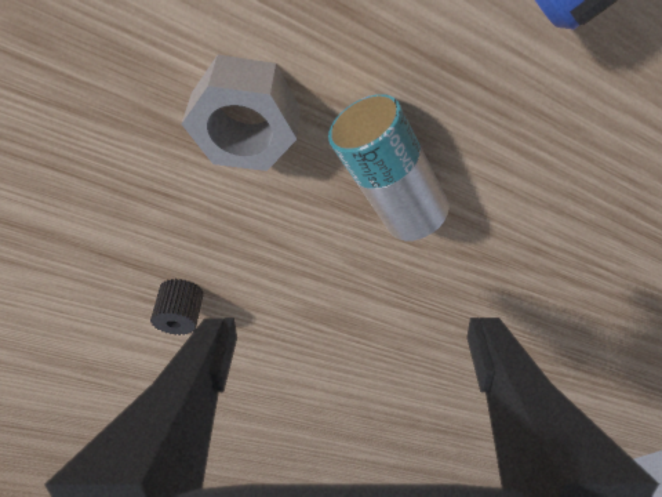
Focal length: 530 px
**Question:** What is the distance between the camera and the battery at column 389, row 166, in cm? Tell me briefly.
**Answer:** I'd estimate 17.1 cm.

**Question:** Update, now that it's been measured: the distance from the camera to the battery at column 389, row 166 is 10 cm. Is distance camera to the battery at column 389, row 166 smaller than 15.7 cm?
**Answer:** yes

